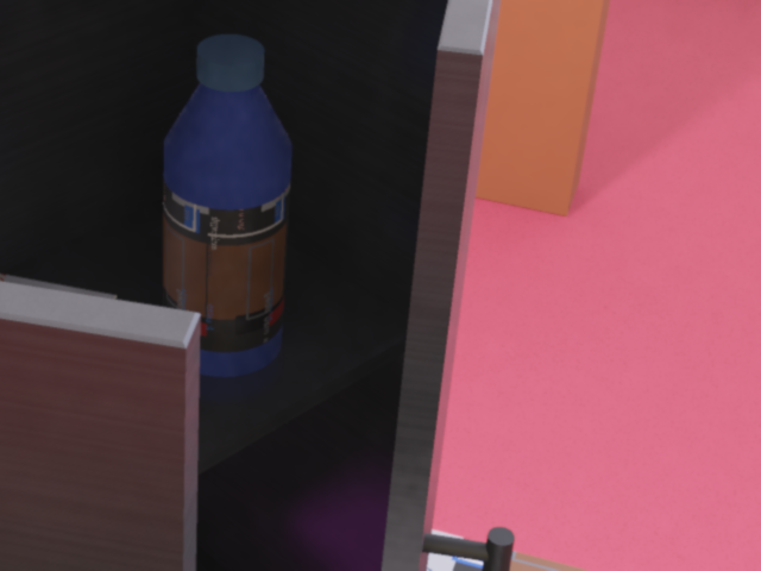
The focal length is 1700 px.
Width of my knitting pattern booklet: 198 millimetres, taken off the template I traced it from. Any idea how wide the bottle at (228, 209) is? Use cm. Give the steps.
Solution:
Depth ≈ 79.1 cm
Endpoints: (163, 204), (288, 207)
Size in pixels = √((288 − 163)² + (207 − 204)²) = 125 px
Physical size = depth × size in pixels / focal length = 79.1 × 125 / 1700 = 5.8 cm
